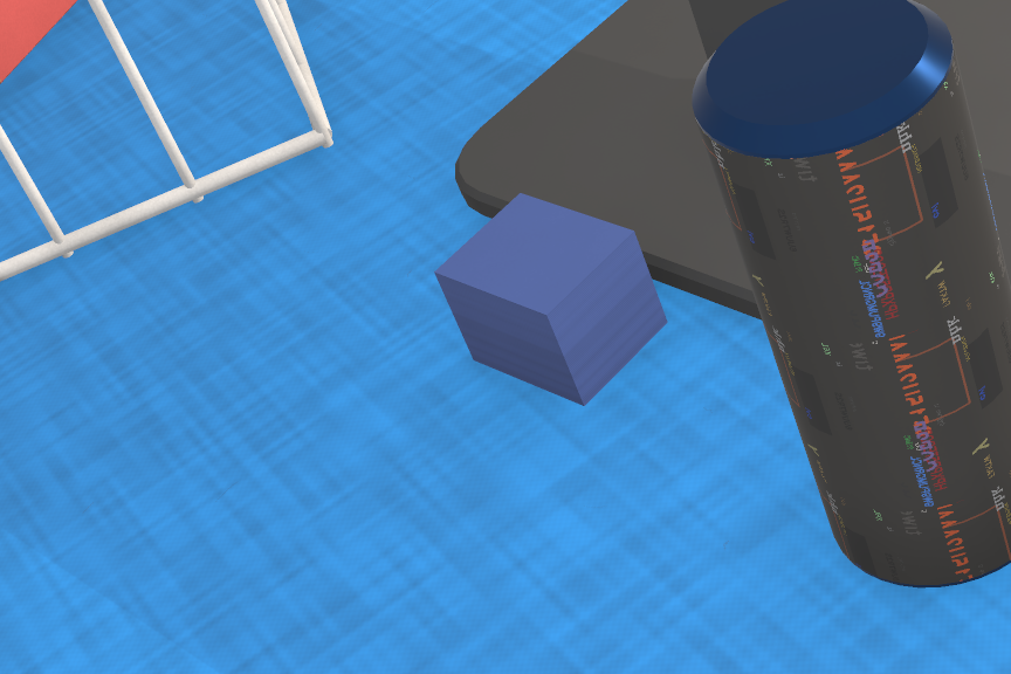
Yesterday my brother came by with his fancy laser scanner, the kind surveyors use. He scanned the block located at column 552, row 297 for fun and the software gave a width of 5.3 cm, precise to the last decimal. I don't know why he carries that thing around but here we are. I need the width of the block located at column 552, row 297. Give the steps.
Real size = 5.3 cm (from the question)
So the width is 5.3 cm.
